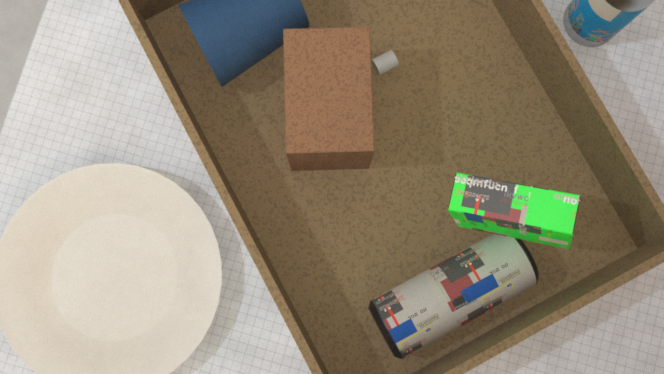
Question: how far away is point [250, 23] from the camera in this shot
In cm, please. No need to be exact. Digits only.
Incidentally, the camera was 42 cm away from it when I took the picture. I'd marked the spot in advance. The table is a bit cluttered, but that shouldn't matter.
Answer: 42

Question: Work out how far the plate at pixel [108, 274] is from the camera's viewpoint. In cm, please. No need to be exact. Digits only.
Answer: 45

